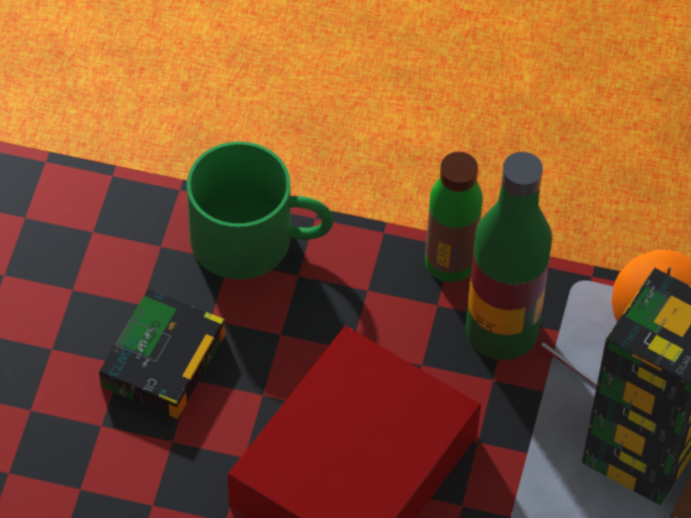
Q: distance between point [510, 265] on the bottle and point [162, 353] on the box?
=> 0.3 m
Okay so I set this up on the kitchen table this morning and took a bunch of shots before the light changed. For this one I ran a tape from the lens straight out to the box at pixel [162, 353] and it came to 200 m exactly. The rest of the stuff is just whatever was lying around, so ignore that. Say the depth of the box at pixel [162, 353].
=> 200 m can't be right. It looks like about 2.17 m.
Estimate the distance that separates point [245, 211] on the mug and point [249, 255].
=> 0.07 m
